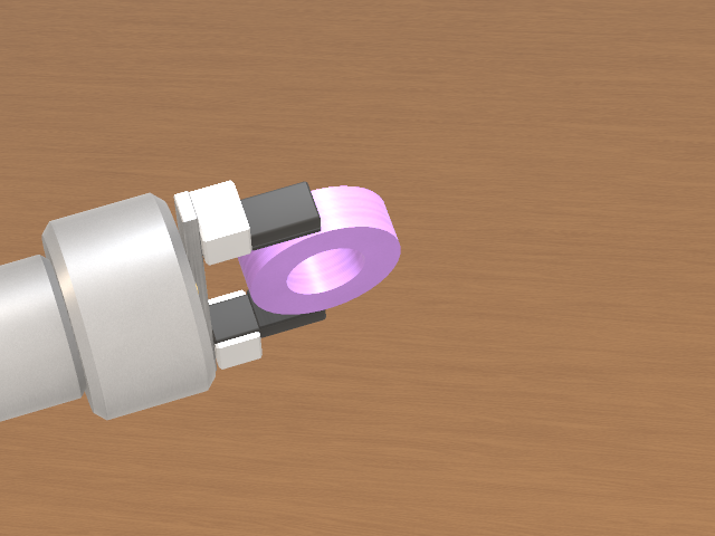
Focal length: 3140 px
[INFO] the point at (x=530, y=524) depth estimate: 286.2 cm
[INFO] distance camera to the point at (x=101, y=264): 117.7 cm
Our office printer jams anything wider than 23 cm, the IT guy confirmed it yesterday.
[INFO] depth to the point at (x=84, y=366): 117.9 cm
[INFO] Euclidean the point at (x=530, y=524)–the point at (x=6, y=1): 157.9 cm
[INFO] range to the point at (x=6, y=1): 418.6 cm
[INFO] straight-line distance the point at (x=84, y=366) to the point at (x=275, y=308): 9.1 cm
